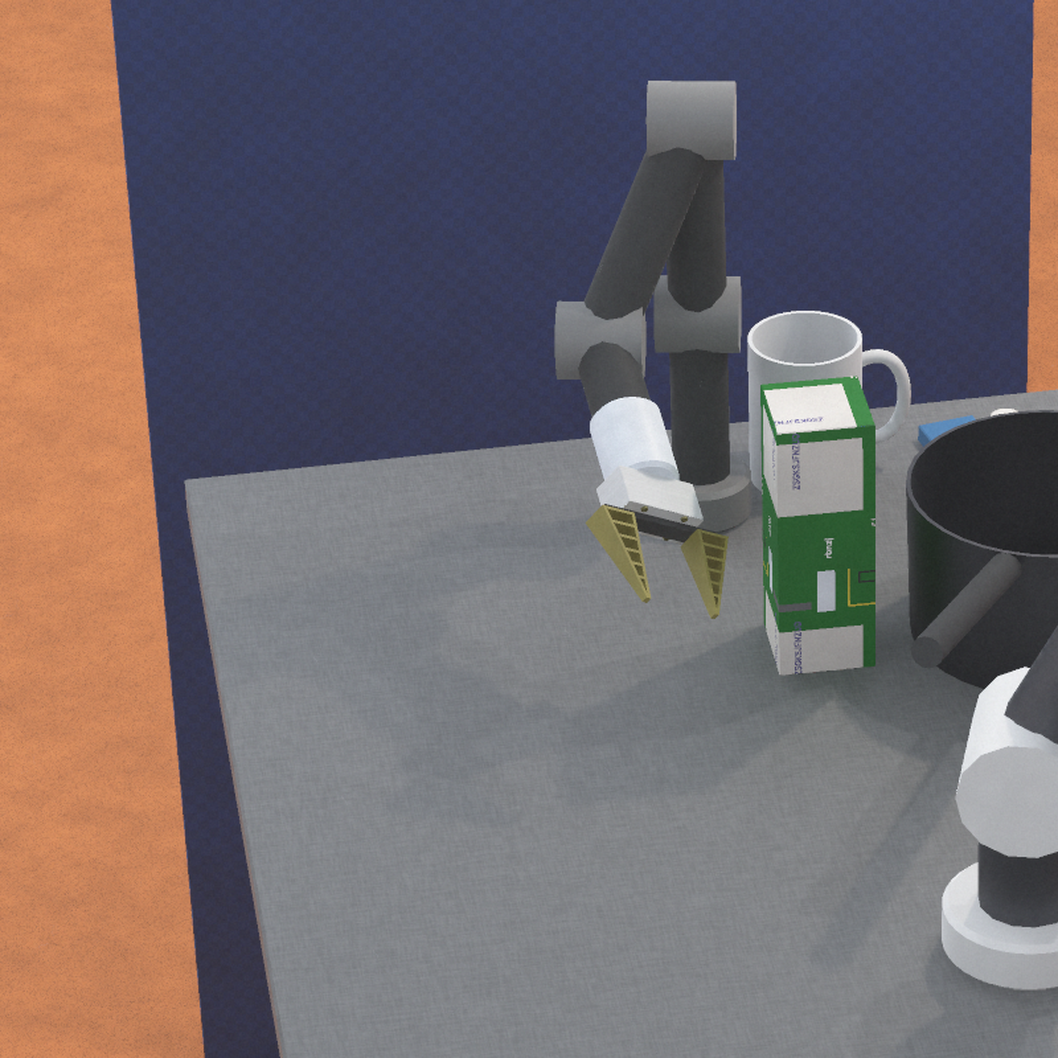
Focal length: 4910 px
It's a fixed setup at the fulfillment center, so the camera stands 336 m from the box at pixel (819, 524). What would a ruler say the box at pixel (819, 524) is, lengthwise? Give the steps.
336 m can't be right, so I'll go by the picture.
Depth ≈ 335.9 cm
Endpoints: (817, 380), (821, 671)
Apparent size = sqrt((821 - 817)^2 + (671 - 380)^2) = 291 px
Physical size = depth * apparent size / focal length = 335.9 * 291 / 4910 = 19.9 cm
